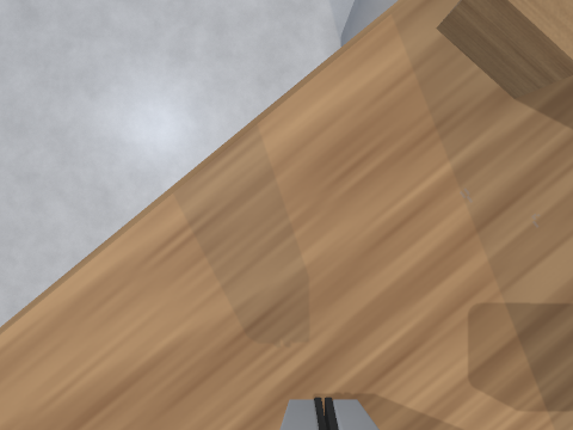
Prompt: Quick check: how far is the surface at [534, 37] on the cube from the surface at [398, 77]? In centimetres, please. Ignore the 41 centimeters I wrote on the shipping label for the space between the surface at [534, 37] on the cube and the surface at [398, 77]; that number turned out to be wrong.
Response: 3.6 centimeters.

